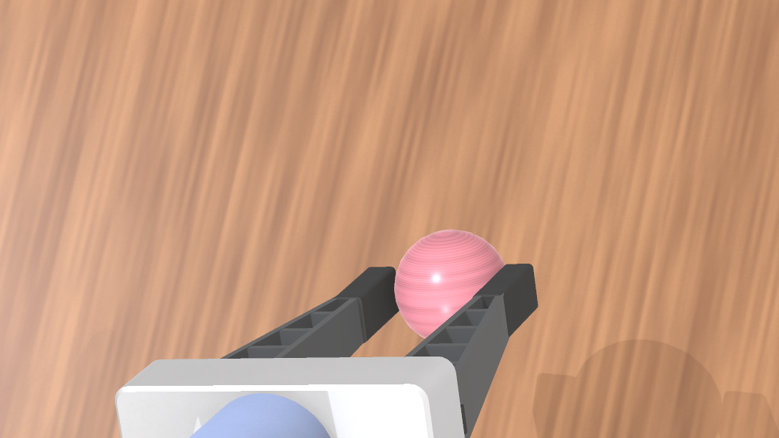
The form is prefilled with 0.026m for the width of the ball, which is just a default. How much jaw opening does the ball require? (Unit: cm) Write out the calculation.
Depth ~ 106.0 cm
Endpoints: (400, 313), (478, 235)
Span in pixels = sqrt((478 - 400)**2 + (313 - 235)**2) = 110 px
Focal length ~ 3310 px
Physical span = depth * span in pixels / focal length = 106.0 * 110 / 3310 = 3.5 cm
